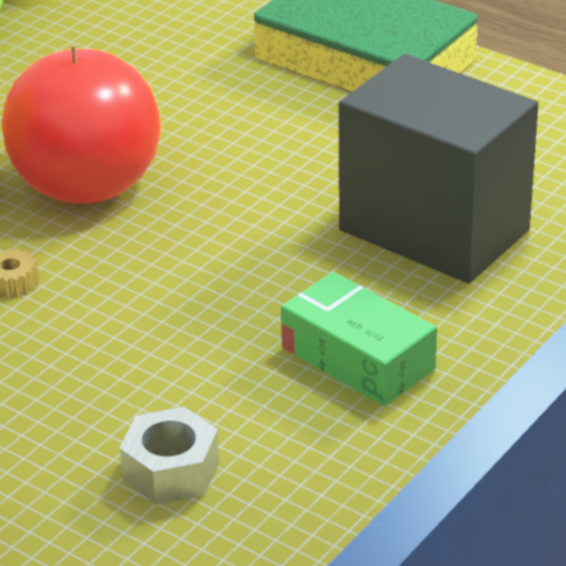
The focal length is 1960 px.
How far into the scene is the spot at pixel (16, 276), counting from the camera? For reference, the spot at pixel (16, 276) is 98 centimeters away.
98 centimeters
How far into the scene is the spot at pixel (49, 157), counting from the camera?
About 100.6 centimeters
